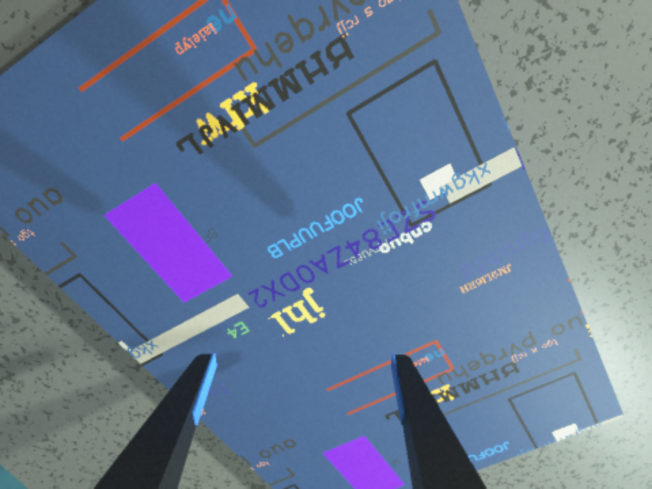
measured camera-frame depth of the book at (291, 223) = 16 cm
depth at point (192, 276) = 17 cm
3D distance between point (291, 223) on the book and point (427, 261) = 5 cm
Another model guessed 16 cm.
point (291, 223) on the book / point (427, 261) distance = 5 cm
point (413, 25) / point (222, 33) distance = 6 cm
